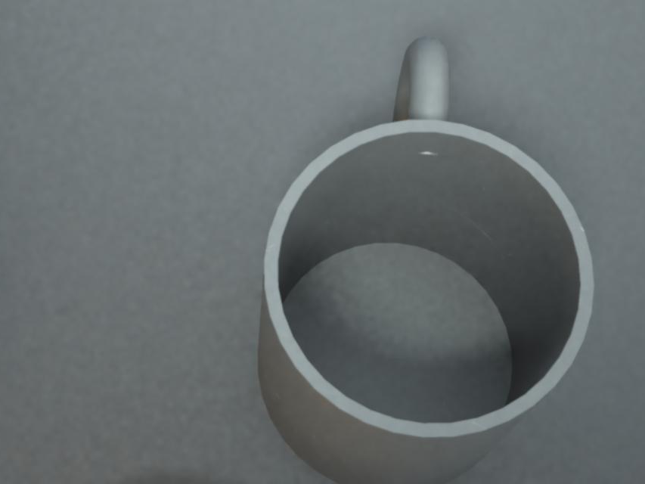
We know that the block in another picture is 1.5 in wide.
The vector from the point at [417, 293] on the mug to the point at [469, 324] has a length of 0.7 in.
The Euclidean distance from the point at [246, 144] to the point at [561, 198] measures 4.8 in.
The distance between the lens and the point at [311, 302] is 15.9 in.
